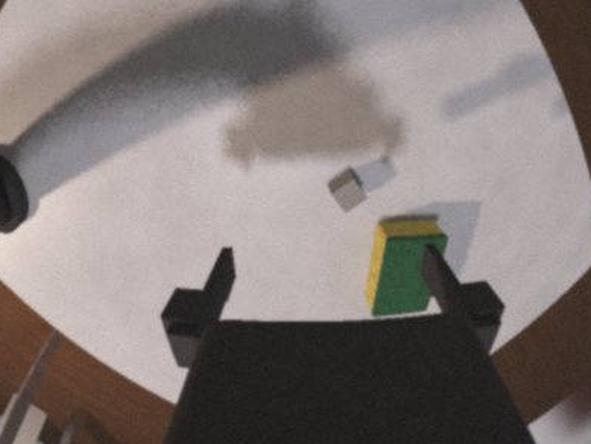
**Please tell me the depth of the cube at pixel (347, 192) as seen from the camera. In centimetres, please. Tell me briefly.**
The camera is separated from the cube at pixel (347, 192) by 27.3 centimetres.

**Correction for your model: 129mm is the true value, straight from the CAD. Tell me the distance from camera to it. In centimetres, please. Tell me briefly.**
The distance from the camera to the cube at pixel (347, 192) is 12.9 centimetres.

